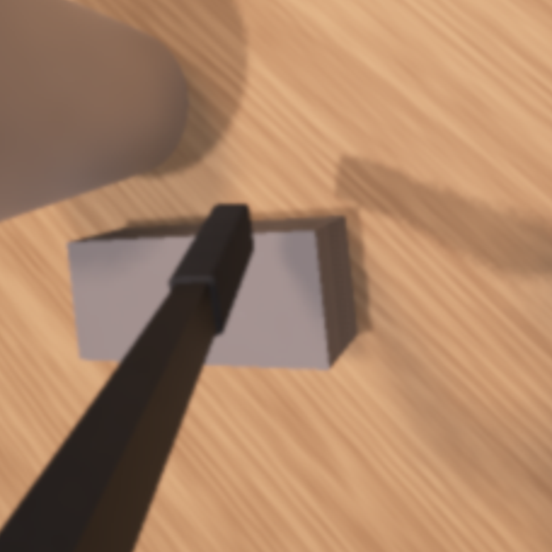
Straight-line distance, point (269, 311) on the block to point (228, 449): 86 mm.
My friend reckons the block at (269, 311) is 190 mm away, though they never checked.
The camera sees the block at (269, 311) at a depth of 186 mm.
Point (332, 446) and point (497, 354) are 76 mm apart.
